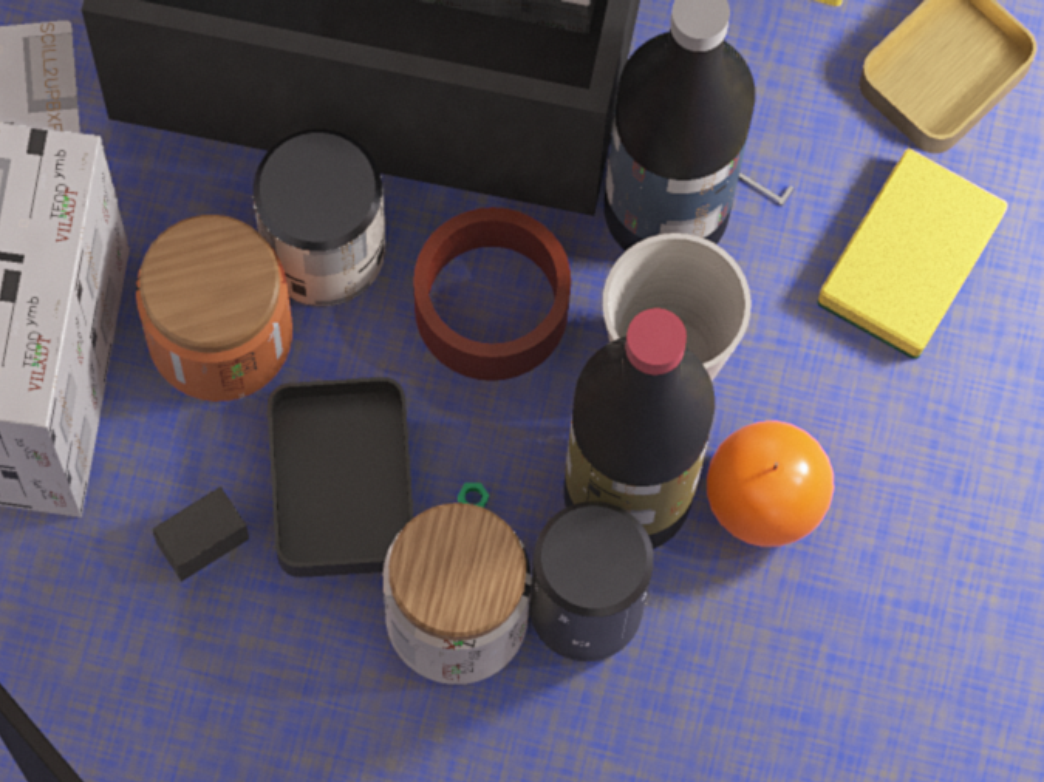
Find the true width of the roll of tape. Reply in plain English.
The roll of tape measures 9 cm across.
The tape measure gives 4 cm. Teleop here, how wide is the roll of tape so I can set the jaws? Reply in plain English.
Width-wise, the roll of tape comes in at 4 cm.
